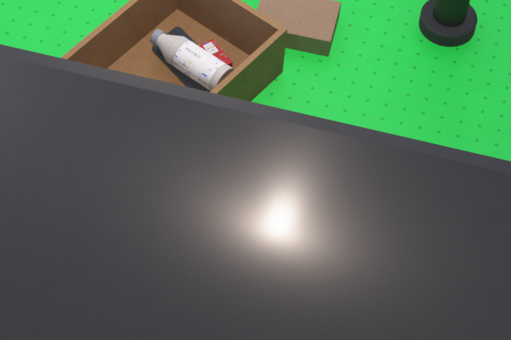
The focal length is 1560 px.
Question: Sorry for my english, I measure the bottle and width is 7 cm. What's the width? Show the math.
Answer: Physical span ≈ 7.0 cm, as given
No estimate is needed, so the answer is 7.0 cm.
